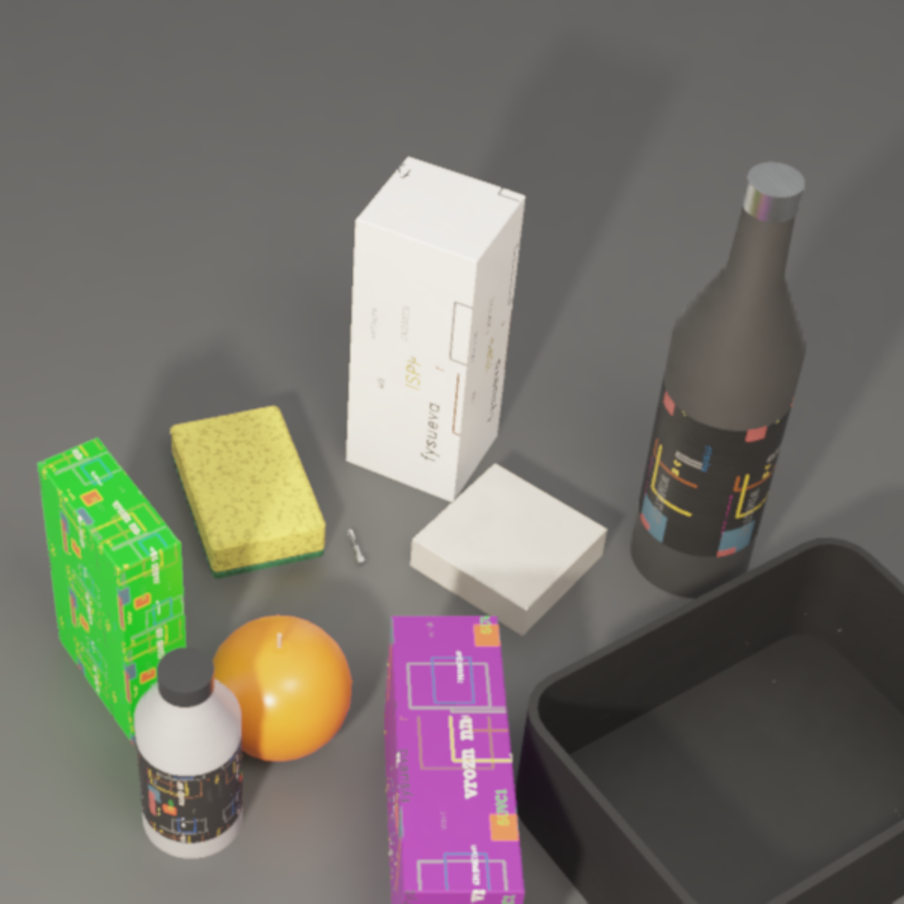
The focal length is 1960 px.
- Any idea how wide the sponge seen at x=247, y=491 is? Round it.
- Roughly 8 centimetres.
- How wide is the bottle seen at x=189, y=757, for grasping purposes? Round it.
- 5 centimetres, roughly.
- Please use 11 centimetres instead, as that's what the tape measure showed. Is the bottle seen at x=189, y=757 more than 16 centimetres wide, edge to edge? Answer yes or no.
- no
